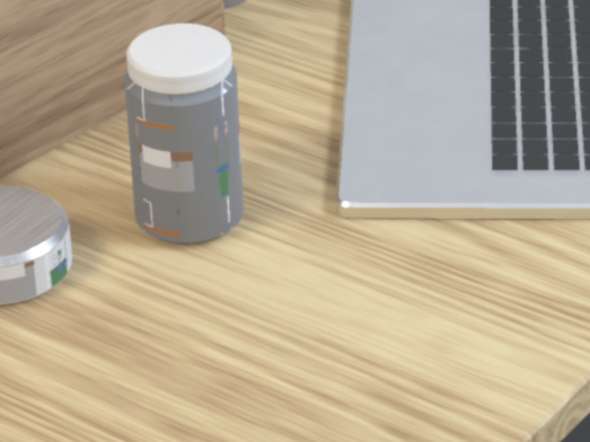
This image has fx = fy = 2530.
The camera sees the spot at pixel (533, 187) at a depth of 5 ft.
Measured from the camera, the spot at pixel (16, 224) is 5 ft away.
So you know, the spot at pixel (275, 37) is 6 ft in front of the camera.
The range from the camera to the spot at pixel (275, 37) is 6 ft.
